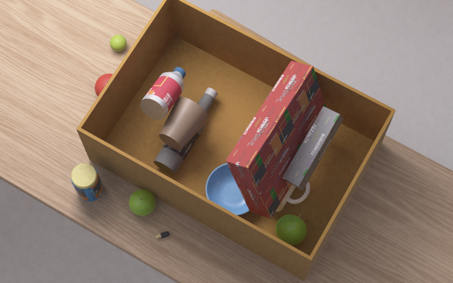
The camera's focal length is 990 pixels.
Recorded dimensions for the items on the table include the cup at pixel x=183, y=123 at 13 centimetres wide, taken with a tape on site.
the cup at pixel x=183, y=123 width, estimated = 13 centimetres
